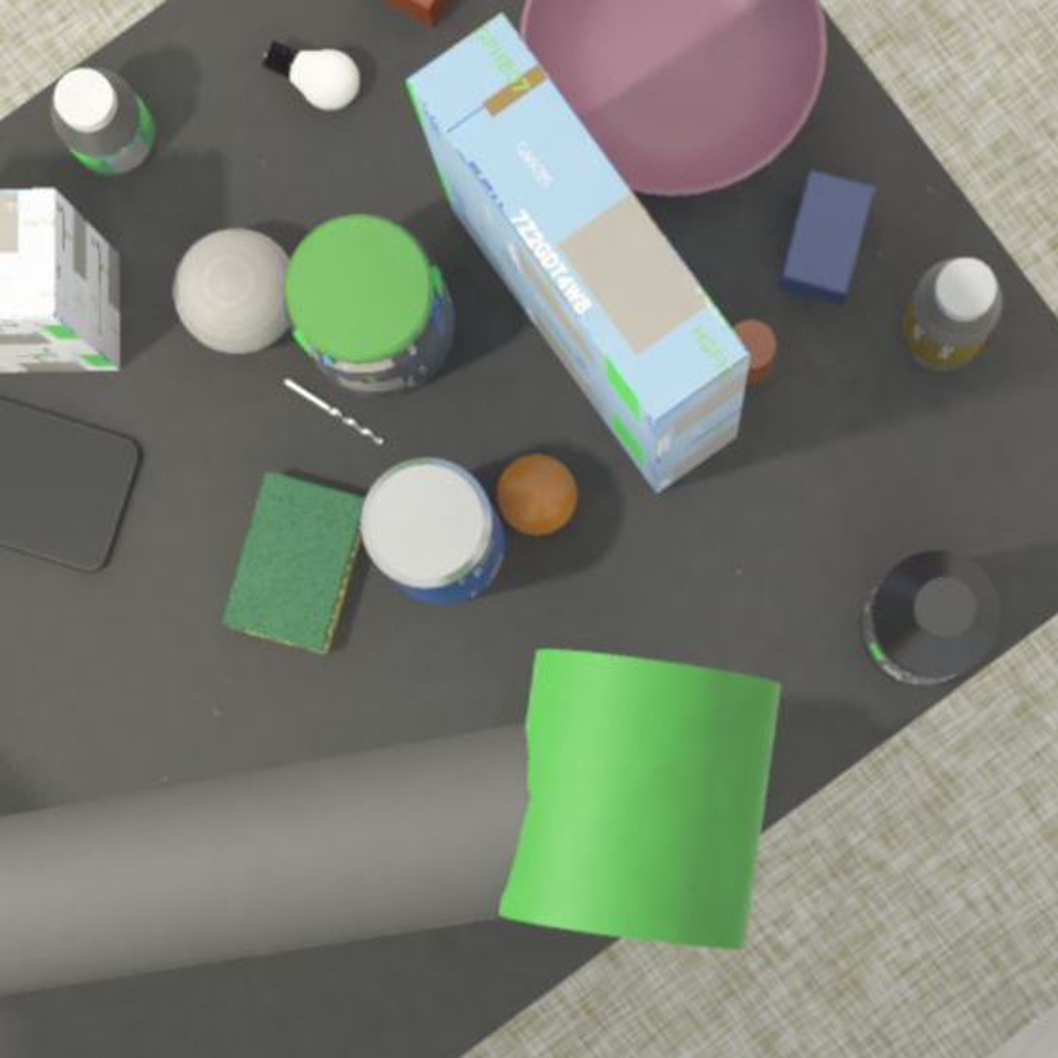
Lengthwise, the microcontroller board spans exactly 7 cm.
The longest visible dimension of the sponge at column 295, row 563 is 9 cm.
